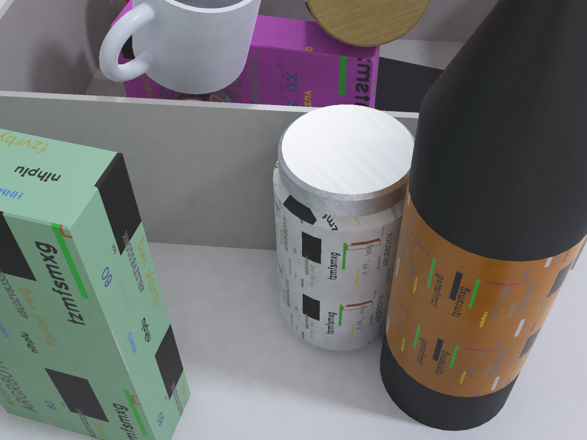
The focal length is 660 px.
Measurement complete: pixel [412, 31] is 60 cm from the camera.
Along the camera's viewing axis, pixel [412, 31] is 60 cm out.
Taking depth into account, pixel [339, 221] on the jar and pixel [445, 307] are 6.3 cm apart.
